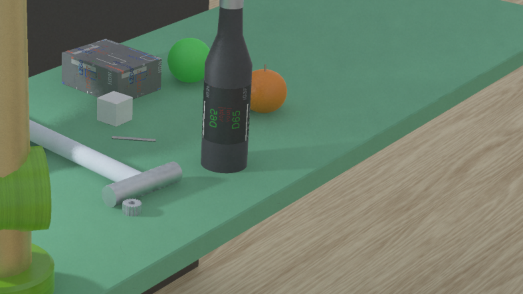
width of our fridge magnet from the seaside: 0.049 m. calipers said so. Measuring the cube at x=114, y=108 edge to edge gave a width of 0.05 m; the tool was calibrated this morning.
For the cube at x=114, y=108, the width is 0.05 m.
